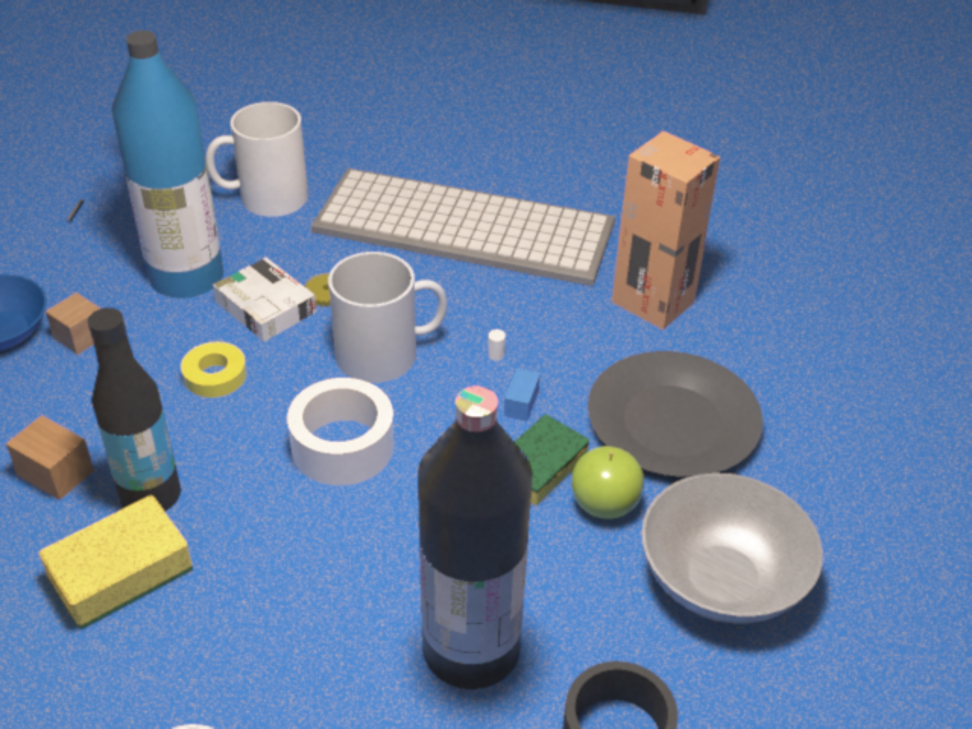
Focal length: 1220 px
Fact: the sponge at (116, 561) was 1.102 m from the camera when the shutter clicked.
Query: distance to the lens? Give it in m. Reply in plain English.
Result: The answer is 1.102 m.
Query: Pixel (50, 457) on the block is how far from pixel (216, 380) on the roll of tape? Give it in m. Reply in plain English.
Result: I get 0.195 m.
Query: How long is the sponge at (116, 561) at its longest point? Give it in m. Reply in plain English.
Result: It's 0.116 m long.
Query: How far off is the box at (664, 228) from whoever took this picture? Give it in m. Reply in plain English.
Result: It's 1.318 m away.
